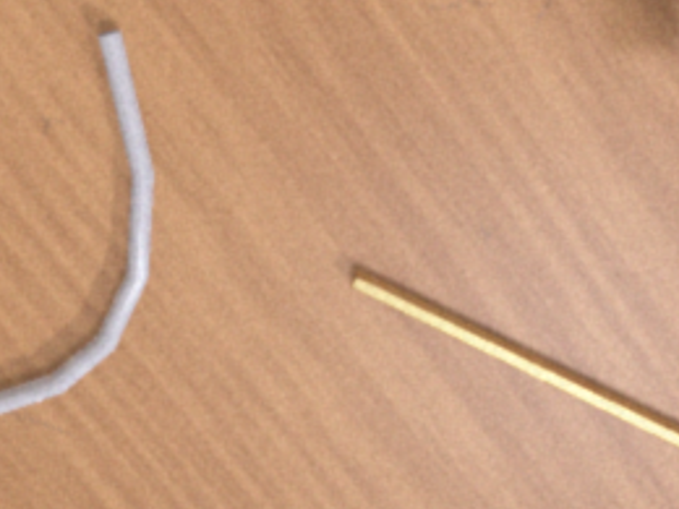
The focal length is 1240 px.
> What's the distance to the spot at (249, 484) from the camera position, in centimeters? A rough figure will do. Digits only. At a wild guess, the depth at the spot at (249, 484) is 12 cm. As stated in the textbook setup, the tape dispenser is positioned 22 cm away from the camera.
22
